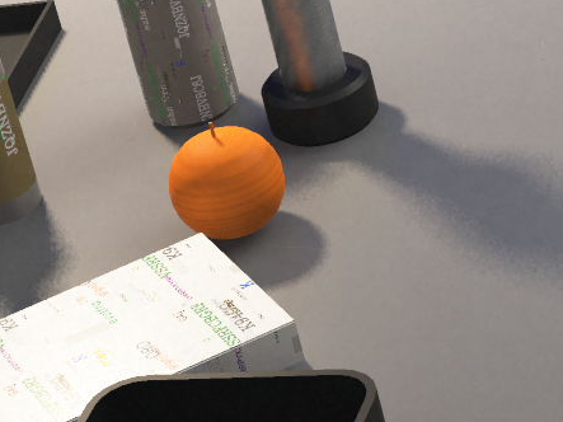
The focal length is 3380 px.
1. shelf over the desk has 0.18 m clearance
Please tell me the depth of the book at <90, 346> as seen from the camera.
2.01 m
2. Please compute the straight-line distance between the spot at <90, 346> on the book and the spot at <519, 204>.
0.29 m
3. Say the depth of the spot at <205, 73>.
2.27 m
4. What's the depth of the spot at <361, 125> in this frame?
2.22 m
